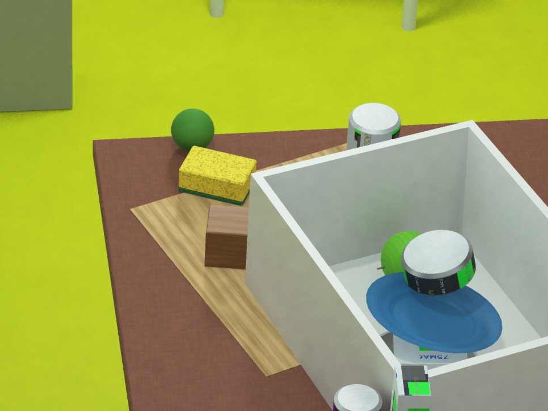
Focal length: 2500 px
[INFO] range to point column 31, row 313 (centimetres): 420
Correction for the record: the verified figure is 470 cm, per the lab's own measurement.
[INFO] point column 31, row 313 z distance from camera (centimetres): 470
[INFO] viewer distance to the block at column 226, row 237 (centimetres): 342
